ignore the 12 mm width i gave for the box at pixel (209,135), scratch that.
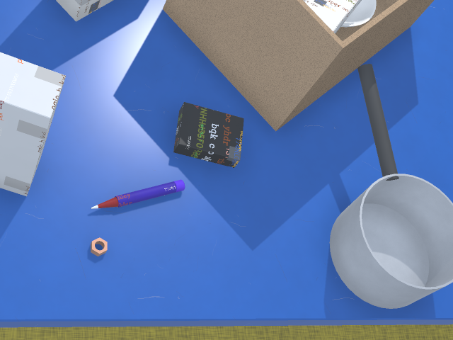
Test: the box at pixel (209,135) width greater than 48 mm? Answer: yes
